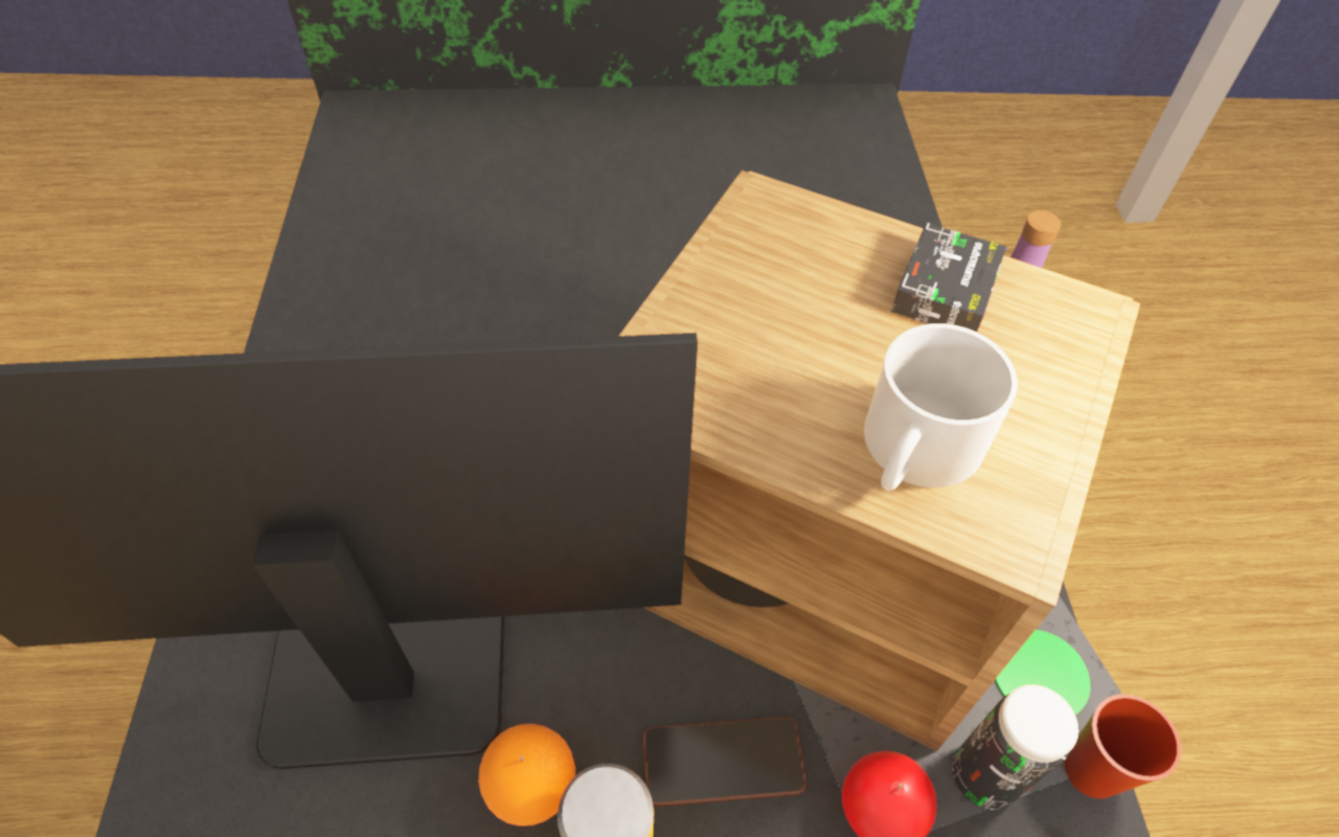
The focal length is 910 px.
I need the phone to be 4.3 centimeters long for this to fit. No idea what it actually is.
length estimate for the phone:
14.3 centimeters.
